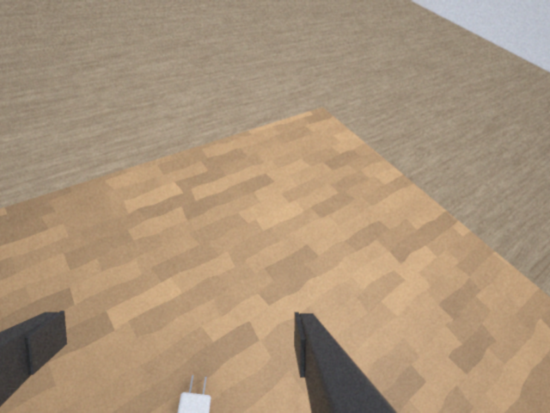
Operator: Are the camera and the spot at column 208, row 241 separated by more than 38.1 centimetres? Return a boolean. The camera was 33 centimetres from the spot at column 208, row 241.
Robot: false
